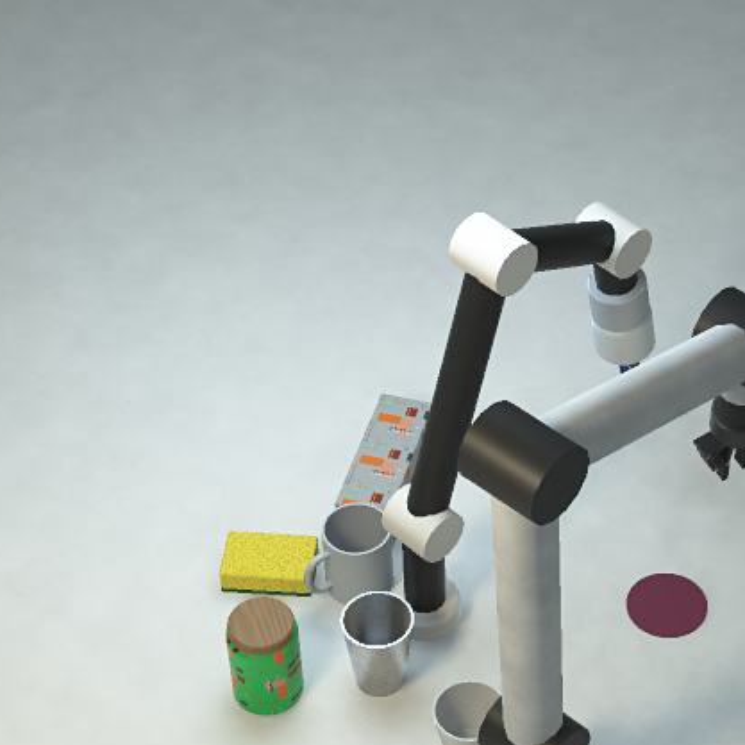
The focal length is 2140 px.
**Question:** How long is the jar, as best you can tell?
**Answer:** 0.14 m

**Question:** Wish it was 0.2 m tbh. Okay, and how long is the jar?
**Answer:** 0.14 m

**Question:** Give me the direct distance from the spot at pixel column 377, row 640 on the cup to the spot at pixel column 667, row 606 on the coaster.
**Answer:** 0.36 m

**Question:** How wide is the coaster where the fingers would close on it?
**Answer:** 0.1 m

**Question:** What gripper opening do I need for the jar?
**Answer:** 0.08 m

